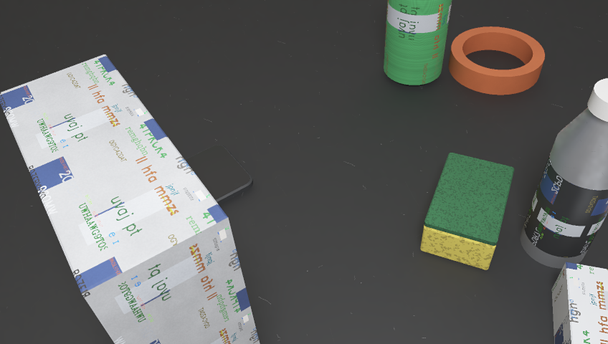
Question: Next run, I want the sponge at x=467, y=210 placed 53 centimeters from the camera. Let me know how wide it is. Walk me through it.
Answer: Depth ≈ 42.7 cm
Edges: (432, 198), (502, 219)
Size in pixels = √((502 - 432)² + (219 - 198)²) = 73 px
Focal length ≈ 540 px
True size = depth · size in pixels / focal length = 42.7 · 73 / 540 = 5.8 cm
